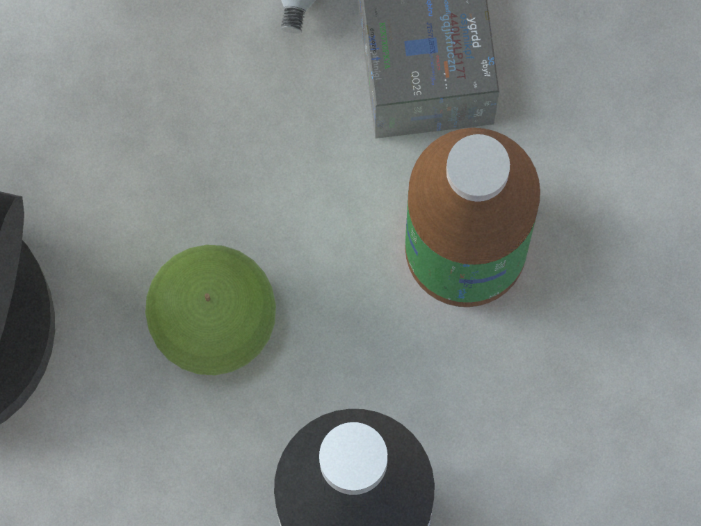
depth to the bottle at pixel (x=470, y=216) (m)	1.62
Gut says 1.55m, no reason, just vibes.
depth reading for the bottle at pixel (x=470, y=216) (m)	1.62
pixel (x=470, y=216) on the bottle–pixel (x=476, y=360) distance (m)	0.18
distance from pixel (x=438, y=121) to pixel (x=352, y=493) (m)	0.35
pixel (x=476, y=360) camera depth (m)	1.78
